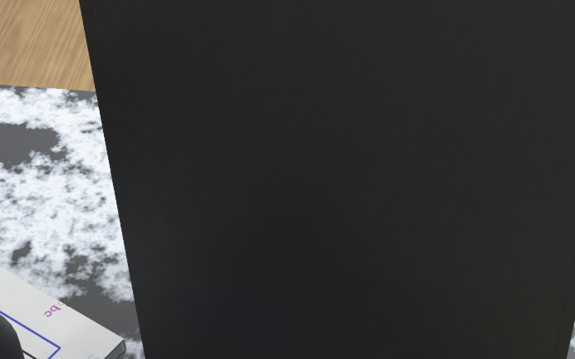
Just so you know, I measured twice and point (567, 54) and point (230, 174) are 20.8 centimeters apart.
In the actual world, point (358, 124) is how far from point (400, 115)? Approx. 2.4 centimeters.
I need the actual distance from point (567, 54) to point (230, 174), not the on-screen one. 20.8 centimeters.
